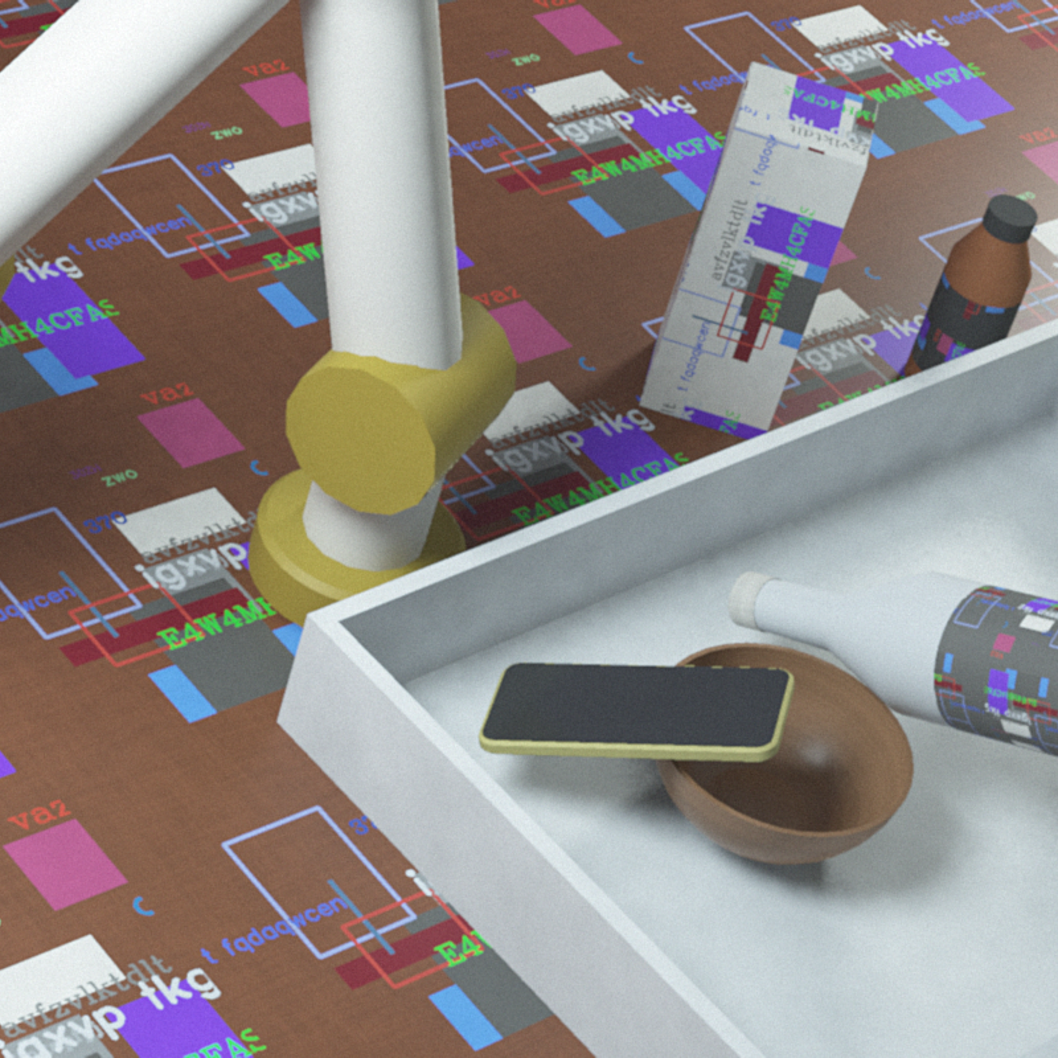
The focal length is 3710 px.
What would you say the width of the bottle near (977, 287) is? Probably around 0.05 meters.
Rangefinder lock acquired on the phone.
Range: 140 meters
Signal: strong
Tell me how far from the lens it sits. 140 meters can't be right. It looks like about 1.85 meters.
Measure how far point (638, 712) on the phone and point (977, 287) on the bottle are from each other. Somewhere around 0.44 meters.
